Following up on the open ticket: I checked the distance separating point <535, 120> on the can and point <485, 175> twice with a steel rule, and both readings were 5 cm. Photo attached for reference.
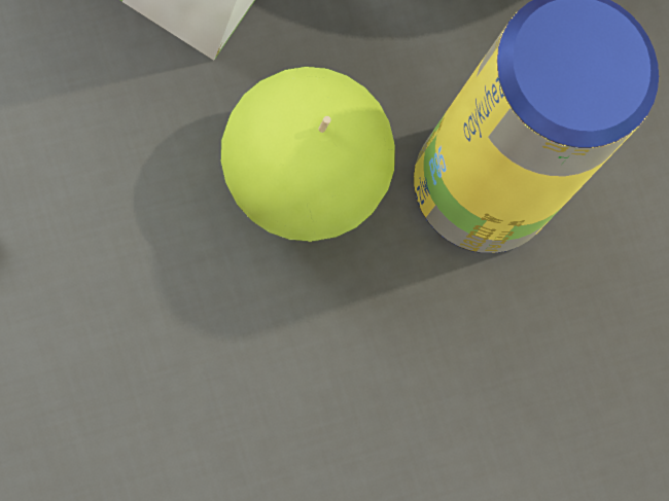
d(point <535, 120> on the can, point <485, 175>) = 5 cm
